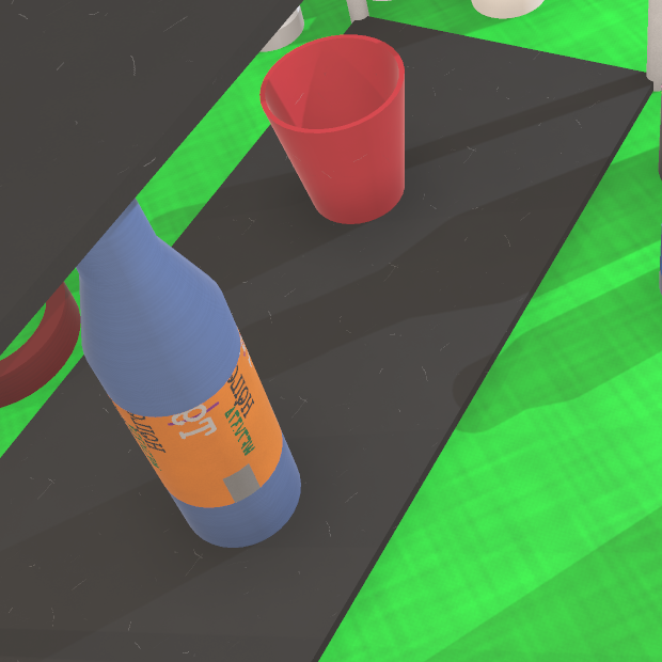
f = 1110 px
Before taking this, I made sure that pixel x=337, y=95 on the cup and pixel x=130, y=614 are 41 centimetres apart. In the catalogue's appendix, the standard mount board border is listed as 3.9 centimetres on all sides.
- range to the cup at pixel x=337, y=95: 84 centimetres
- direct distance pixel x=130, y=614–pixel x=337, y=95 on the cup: 41 centimetres
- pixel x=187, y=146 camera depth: 95 centimetres
